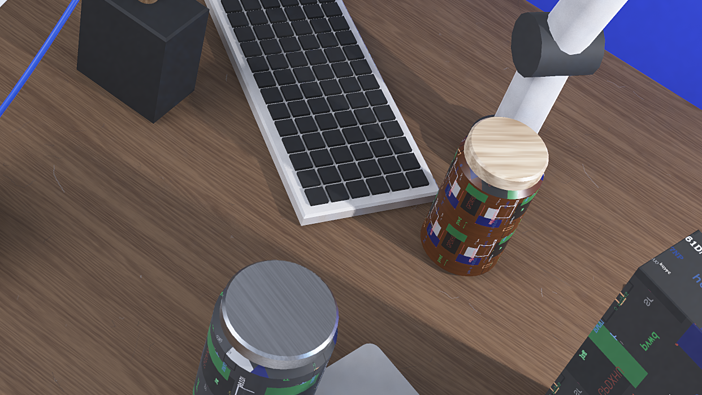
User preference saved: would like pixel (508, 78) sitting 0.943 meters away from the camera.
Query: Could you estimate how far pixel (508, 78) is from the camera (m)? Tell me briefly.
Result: 1.158 meters from the camera.
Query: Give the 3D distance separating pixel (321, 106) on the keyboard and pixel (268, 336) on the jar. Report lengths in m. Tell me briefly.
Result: Somewhere around 0.34 meters.
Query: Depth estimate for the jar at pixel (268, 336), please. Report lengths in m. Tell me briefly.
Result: Depth: 0.76 meters.
